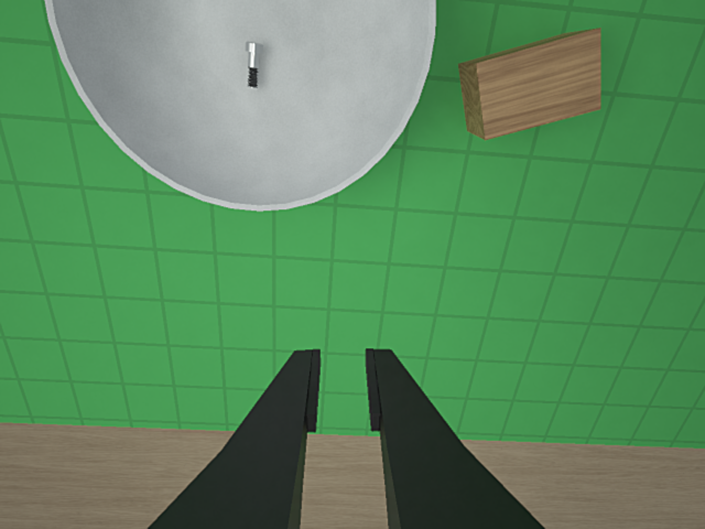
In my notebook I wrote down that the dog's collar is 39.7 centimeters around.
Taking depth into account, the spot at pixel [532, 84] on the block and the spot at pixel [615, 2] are 7.4 centimeters apart.
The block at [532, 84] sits 20.3 centimeters from the camera.
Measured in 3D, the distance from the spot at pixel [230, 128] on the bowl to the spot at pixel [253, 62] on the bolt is 3.8 centimeters.
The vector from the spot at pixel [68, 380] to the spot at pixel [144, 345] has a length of 7.3 centimeters.
